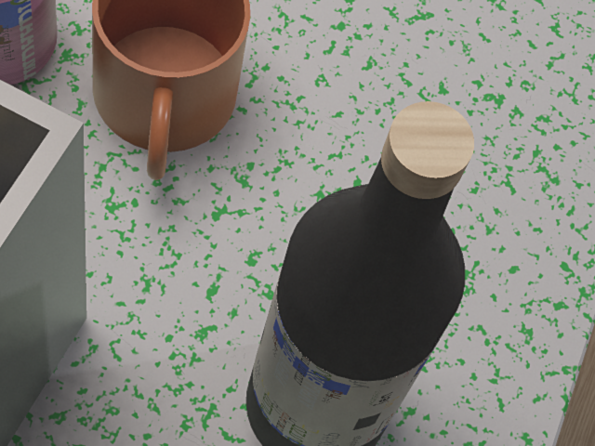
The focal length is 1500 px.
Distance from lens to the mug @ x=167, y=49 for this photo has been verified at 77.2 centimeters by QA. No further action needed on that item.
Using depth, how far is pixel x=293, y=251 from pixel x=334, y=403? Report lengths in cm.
roughly 8.1 centimeters
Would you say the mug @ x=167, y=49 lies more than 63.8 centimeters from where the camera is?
yes
